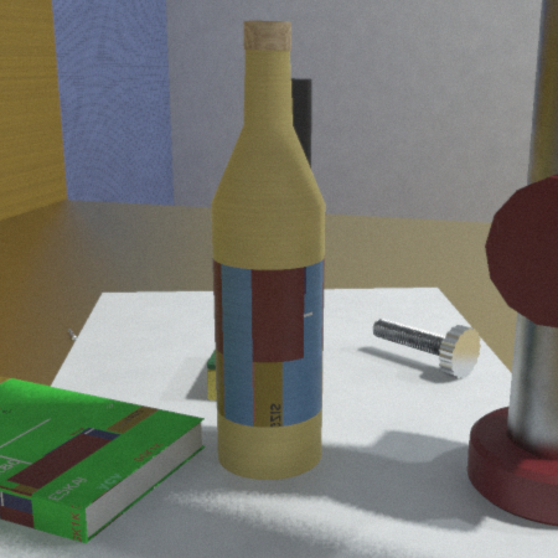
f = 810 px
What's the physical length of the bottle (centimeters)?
30
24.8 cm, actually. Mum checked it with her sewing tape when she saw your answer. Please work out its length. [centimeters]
24.8
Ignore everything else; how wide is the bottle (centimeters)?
6
